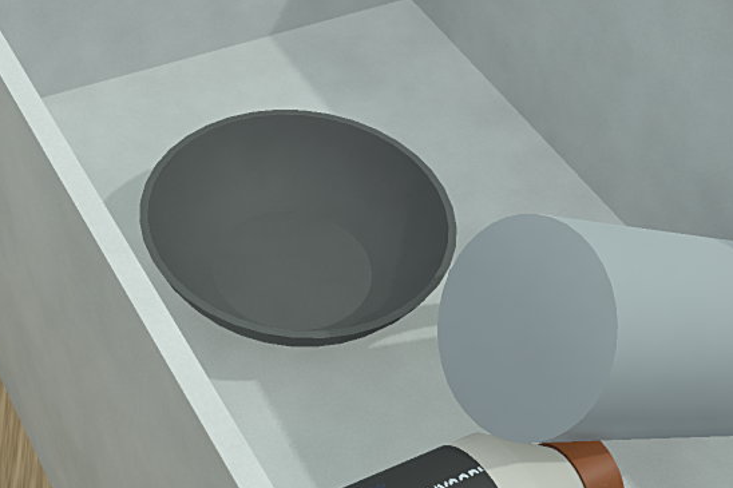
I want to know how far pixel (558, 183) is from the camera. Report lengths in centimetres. 54.5 cm
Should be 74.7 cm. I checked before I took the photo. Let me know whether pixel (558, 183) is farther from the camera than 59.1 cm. Yep
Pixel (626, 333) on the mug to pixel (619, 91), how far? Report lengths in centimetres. 24.8 cm
